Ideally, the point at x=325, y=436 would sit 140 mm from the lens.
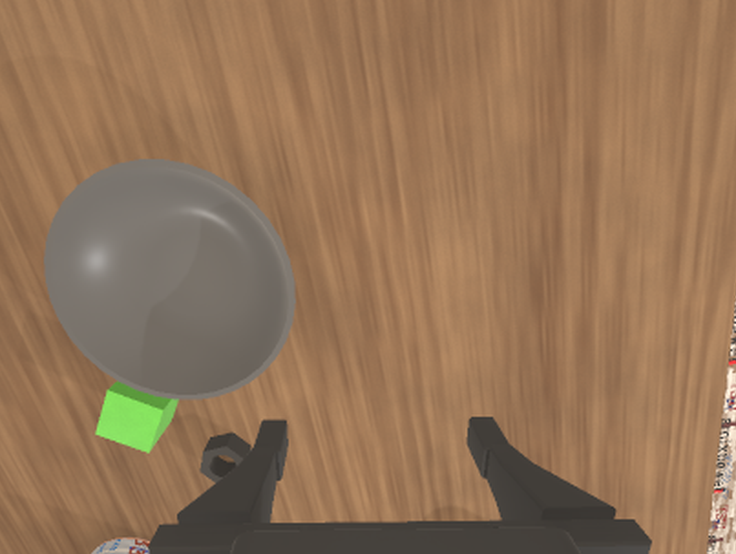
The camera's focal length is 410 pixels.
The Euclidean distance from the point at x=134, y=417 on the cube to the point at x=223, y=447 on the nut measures 52 mm.
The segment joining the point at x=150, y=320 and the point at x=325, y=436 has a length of 121 mm.
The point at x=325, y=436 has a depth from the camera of 242 mm.
